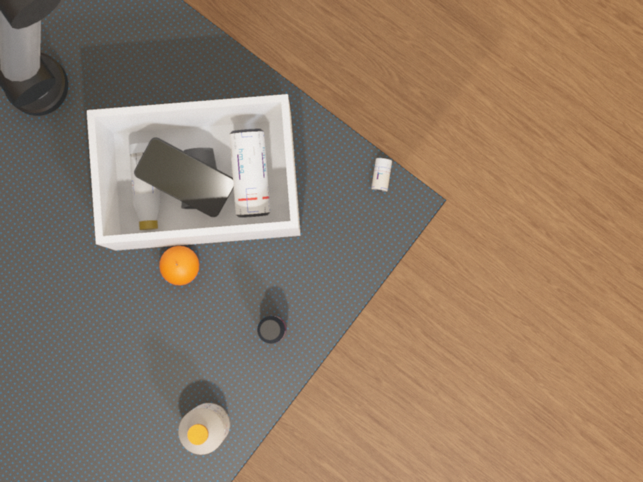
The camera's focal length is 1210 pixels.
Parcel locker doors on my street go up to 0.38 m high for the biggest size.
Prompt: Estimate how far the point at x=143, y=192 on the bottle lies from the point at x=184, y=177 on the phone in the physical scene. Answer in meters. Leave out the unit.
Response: 0.09

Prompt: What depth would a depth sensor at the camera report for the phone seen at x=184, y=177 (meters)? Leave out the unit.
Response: 1.87

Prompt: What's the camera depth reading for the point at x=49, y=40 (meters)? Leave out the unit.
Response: 1.98

